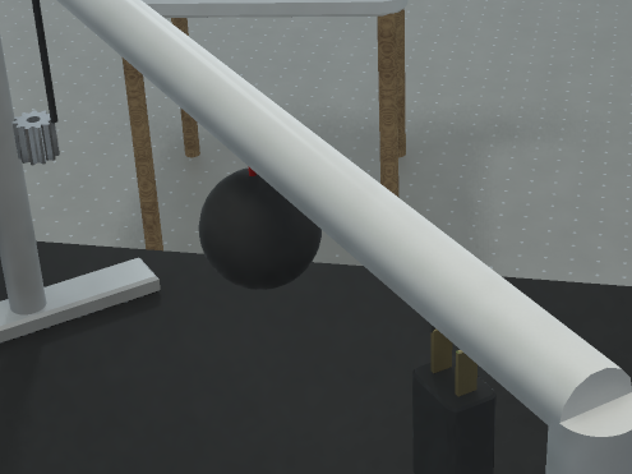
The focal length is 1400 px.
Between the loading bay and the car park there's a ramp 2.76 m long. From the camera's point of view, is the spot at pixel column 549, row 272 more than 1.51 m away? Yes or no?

yes

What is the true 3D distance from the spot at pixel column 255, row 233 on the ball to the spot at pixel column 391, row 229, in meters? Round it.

Around 0.09 m.

